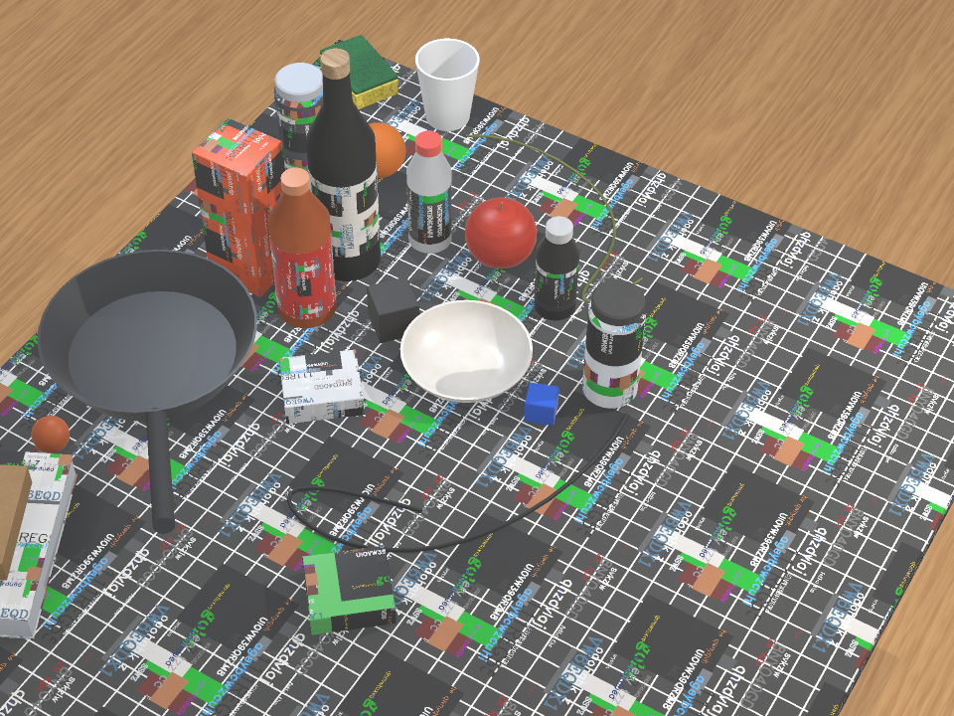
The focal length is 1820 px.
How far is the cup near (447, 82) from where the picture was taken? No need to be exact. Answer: around 2.2 metres
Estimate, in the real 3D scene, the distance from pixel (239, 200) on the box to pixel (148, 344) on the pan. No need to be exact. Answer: around 0.2 metres
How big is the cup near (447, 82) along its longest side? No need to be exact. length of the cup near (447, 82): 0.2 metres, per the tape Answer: 0.2 metres
